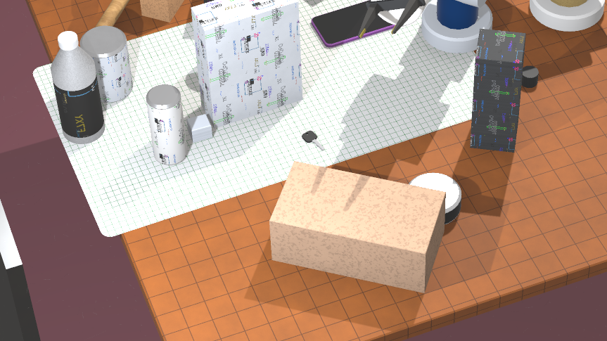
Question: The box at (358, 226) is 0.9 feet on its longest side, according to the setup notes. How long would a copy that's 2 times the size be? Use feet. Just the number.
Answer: 1.8

